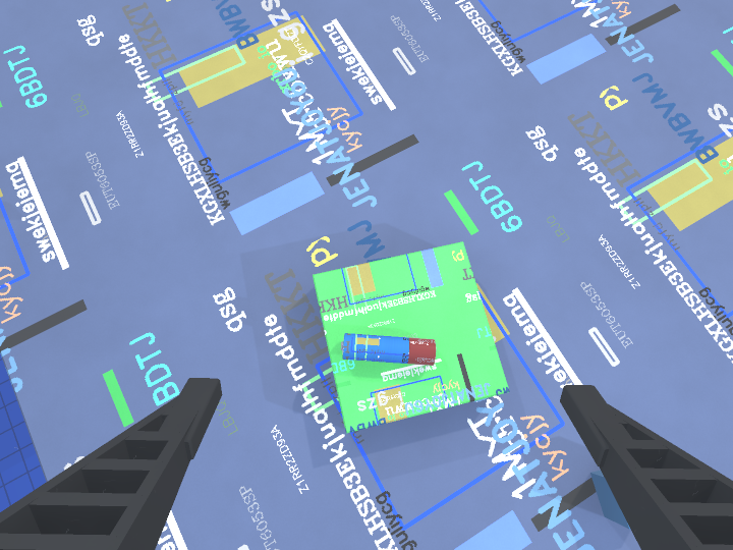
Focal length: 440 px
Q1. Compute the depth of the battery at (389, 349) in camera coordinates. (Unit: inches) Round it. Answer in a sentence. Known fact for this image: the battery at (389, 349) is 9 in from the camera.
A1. That's given as 9 in.

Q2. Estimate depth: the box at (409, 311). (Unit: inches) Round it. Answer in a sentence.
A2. The depth is 10 in.

